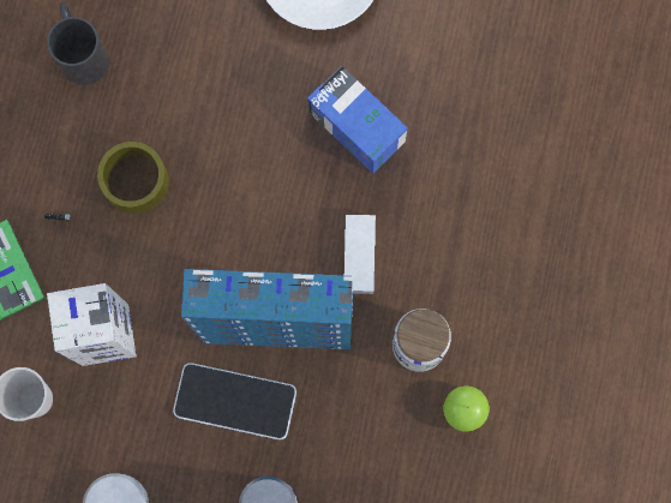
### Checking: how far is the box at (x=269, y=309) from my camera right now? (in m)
1.74

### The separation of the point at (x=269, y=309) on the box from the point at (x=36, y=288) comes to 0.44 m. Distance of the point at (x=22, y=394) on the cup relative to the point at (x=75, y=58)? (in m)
0.48

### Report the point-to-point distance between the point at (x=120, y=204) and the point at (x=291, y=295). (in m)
0.38

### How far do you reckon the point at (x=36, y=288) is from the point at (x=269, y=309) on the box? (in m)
0.44

